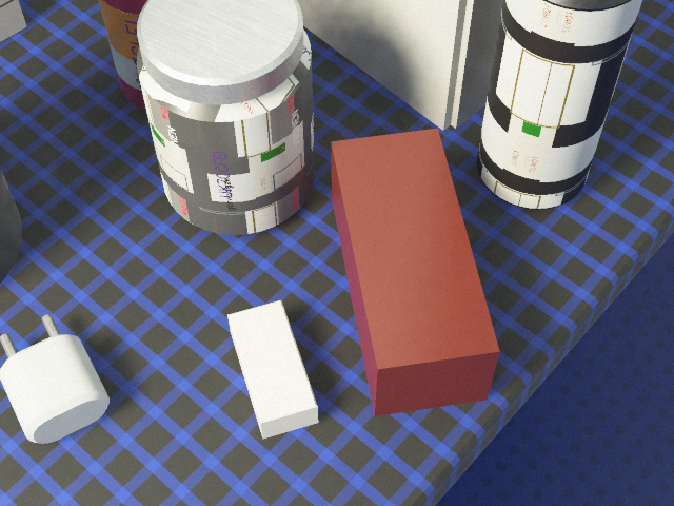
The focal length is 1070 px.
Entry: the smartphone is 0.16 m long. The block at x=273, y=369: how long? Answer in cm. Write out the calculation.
Depth ≈ 44.9 cm
Endpoints: (255, 307), (292, 429)
Size in pixels = √((292 − 255)² + (429 − 307)²) = 127 px
Physical size = depth × size in pixels ÷ focal length = 44.9 × 127 ÷ 1070 = 5.3 cm
